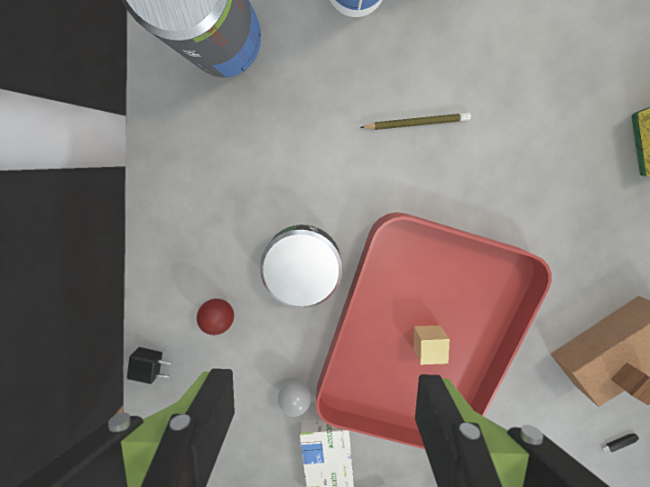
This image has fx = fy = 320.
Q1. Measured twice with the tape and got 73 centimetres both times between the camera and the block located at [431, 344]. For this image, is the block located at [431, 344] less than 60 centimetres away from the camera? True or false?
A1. False.

